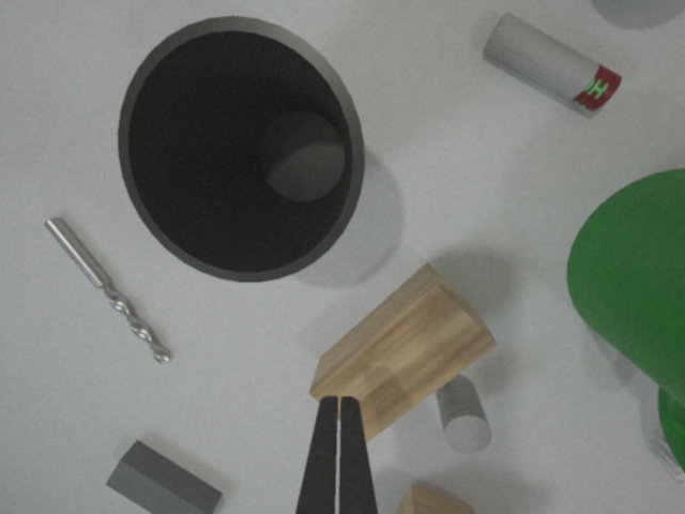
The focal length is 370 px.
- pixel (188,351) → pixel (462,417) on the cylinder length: 14.8 centimetres
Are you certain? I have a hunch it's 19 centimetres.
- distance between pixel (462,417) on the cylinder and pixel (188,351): 14.8 centimetres
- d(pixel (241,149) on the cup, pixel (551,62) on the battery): 12.4 centimetres
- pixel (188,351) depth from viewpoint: 20.8 centimetres
